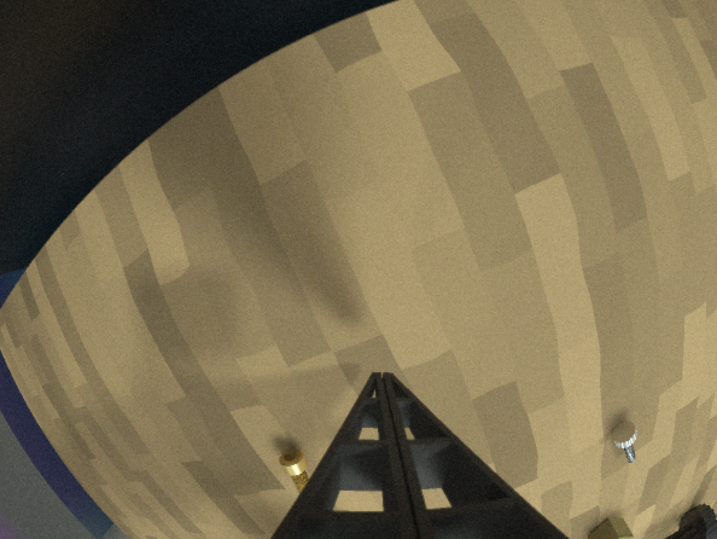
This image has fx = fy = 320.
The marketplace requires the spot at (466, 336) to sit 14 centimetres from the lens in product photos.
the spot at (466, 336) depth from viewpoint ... 12 centimetres
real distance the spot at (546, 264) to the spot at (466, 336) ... 4 centimetres
